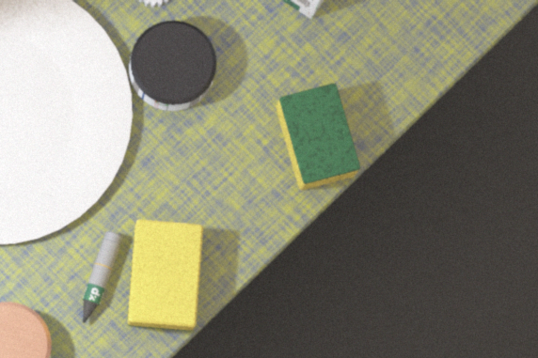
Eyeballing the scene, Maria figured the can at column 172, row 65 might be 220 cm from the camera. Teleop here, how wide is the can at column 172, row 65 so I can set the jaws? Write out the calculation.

Depth ≈ 216.9 cm
Endpoints: (129, 65), (215, 65)
Apparent size = 215 − 129 = 86 px
Focal length ≈ 2220 px
Actual size = depth × apparent size / focal length = 216.9 × 86 / 2220 = 8.4 cm
